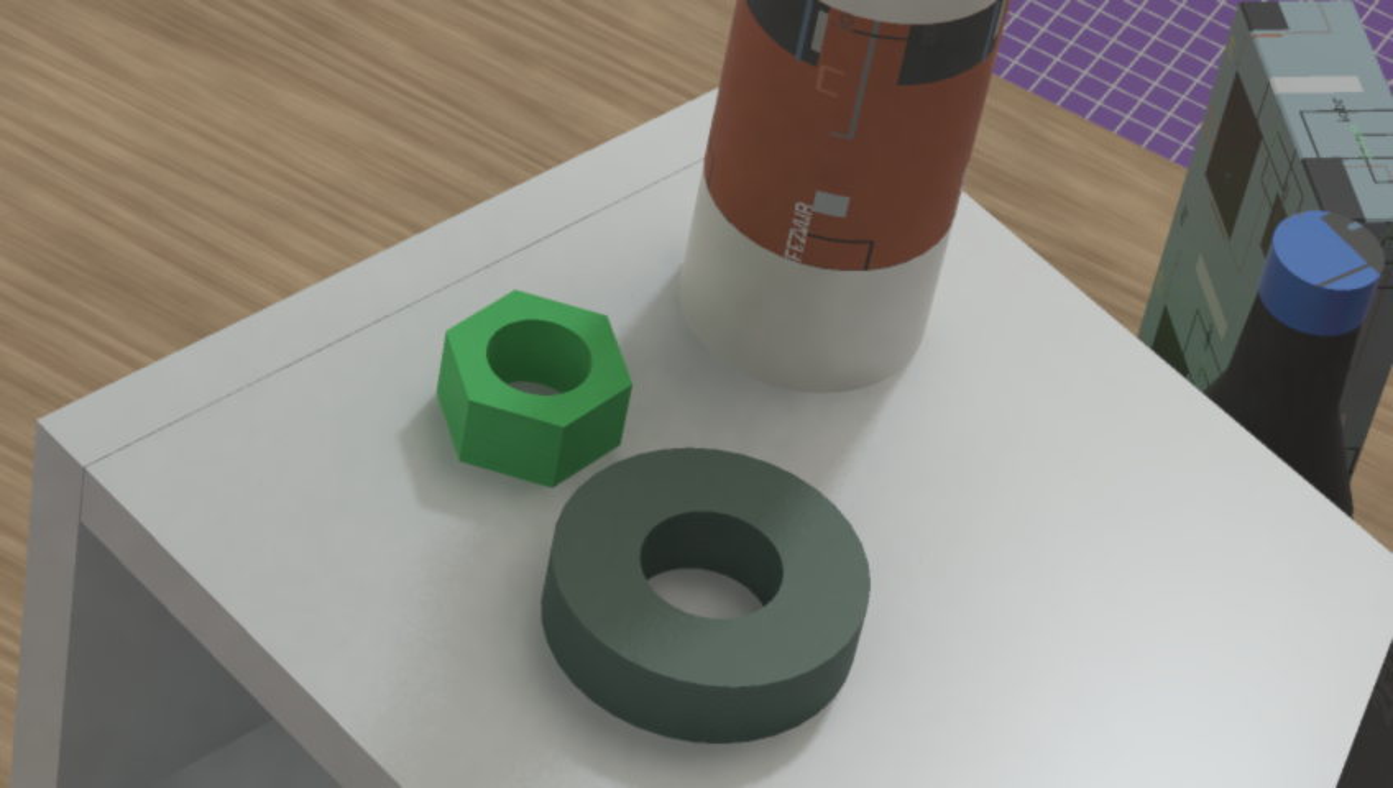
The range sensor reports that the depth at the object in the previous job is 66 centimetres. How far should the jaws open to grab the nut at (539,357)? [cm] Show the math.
Depth ≈ 107.5 cm
Edge pixels: (440, 362), (626, 415)
Apparent span = √((626 - 440)² + (415 - 362)²) = 193 px
Focal length ≈ 4730 px
Physical span = depth × apparent span / focal length = 107.5 × 193 / 4730 = 4.4 cm
